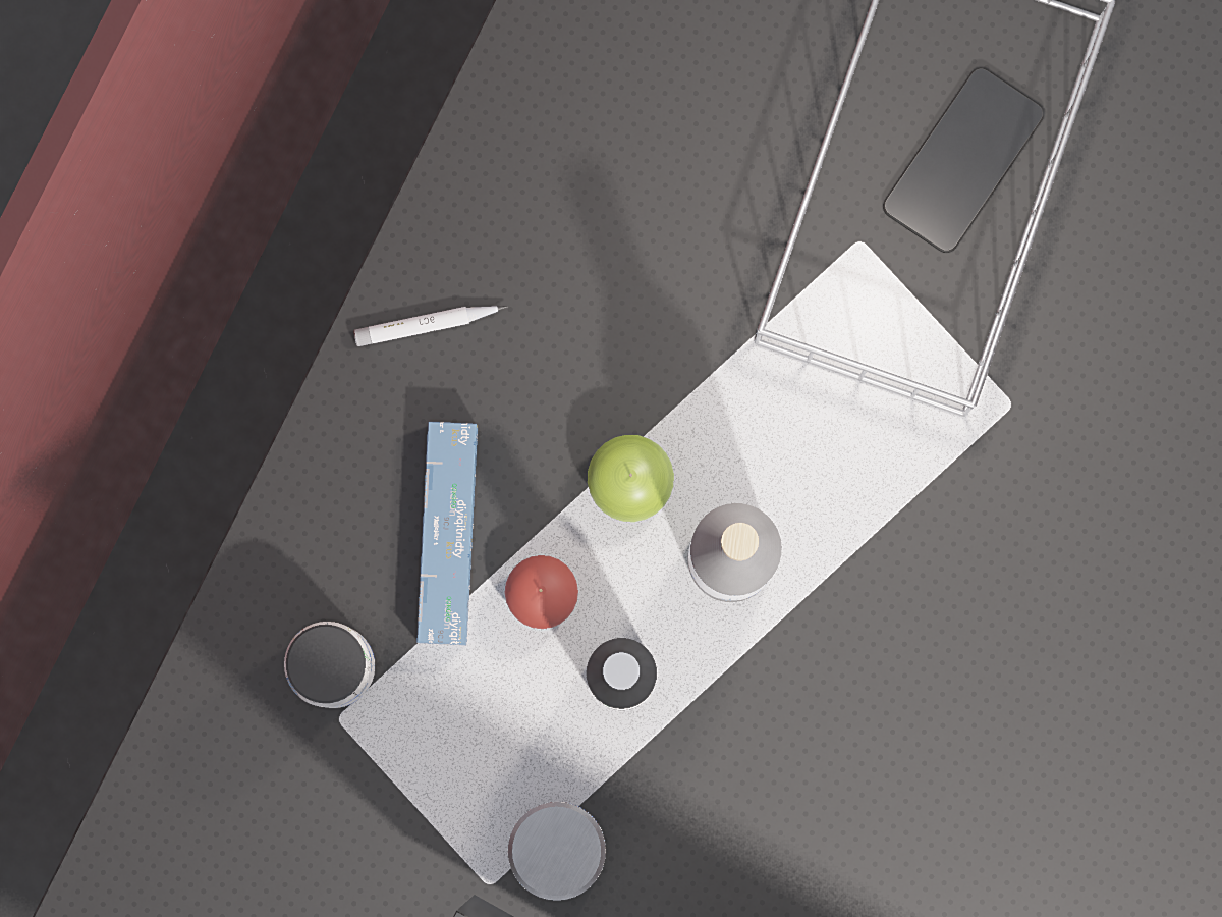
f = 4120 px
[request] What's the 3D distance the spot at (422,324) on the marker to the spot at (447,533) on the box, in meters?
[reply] 0.19
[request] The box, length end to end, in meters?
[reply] 0.19
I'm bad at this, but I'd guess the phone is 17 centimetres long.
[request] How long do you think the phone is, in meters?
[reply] 0.16
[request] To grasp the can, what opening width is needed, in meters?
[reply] 0.08
